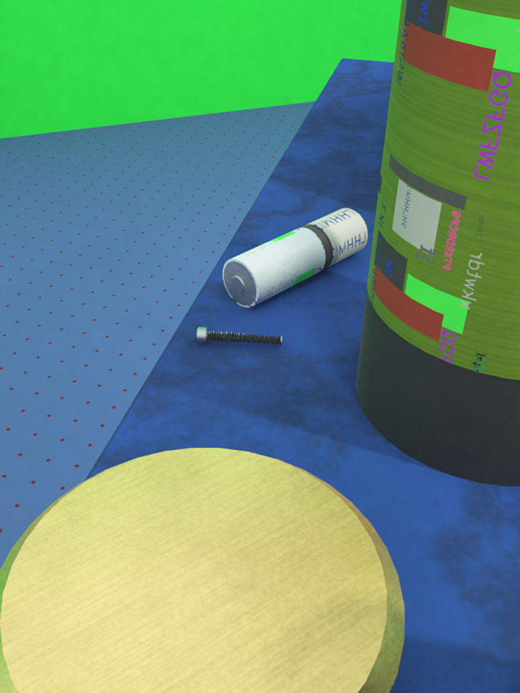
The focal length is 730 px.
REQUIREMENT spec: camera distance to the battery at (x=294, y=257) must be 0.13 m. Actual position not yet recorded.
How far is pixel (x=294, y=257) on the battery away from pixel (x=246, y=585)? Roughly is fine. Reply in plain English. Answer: Straight-line distance, pixel (x=294, y=257) on the battery to pixel (x=246, y=585): 0.17 m.
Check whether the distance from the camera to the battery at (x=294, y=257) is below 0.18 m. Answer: no
